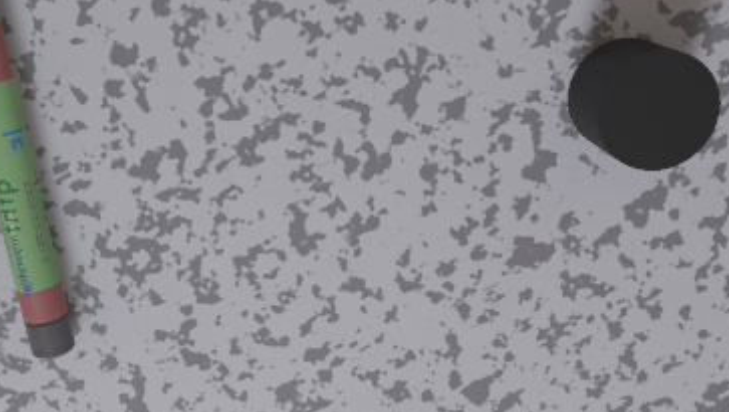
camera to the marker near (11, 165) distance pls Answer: 27.9 centimeters or so.
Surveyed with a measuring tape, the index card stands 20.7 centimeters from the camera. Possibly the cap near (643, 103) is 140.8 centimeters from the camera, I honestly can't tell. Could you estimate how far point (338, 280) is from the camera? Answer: Looks like 31.5 centimeters.
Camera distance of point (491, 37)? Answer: 29.9 centimeters.
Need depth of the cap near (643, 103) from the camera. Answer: Somewhere near 28.2 centimeters.
